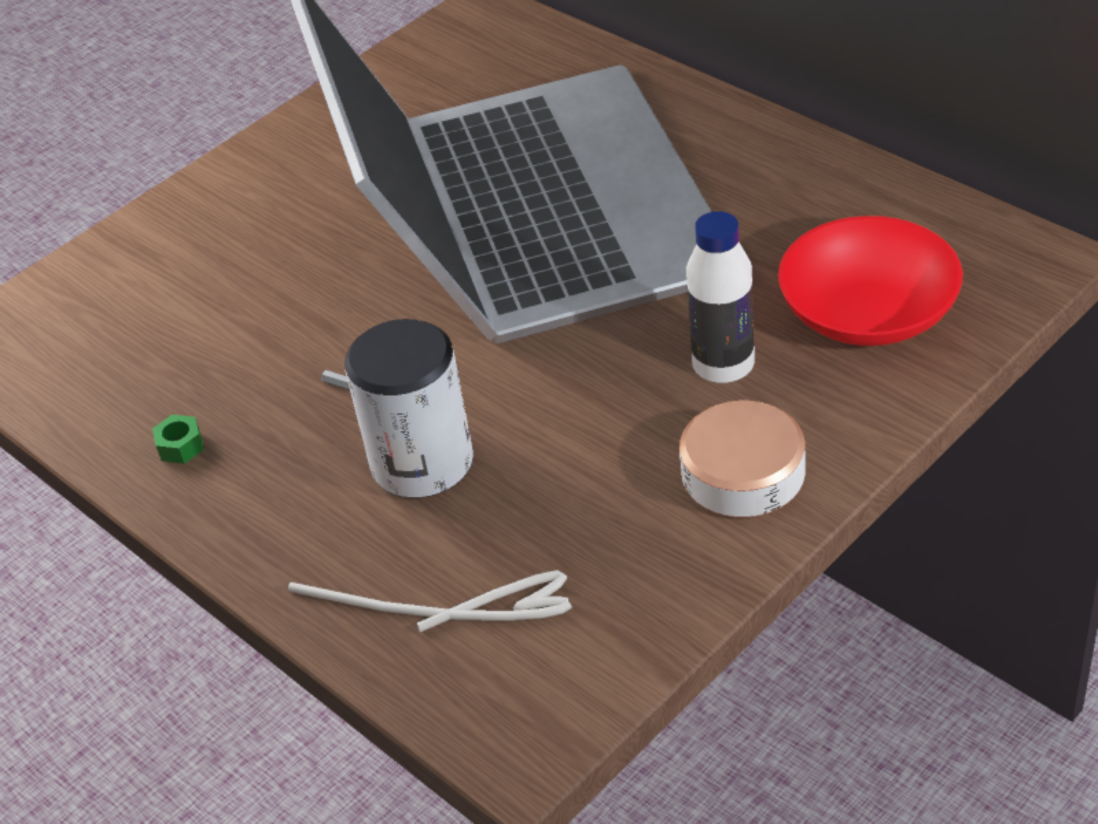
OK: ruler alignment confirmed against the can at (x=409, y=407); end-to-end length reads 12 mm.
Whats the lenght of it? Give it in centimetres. I think there's been a mix-up: it looks like 12.5 centimetres, not 12 mm.
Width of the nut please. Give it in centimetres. Around 3.1 centimetres.
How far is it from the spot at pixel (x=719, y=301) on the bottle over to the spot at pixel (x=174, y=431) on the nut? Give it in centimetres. Around 41.2 centimetres.
